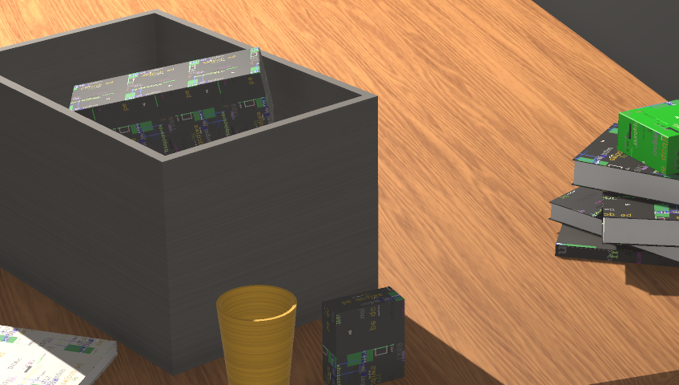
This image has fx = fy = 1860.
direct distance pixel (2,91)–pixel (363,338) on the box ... 46 cm
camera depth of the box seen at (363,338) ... 173 cm
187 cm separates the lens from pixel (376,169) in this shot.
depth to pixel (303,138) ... 179 cm
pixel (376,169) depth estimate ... 187 cm
